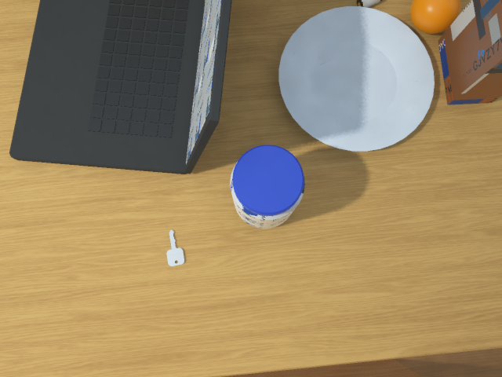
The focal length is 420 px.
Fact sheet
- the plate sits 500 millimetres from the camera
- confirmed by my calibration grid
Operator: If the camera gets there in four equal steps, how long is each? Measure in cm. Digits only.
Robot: 12.5
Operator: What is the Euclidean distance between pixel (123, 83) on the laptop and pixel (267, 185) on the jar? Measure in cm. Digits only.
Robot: 23.9
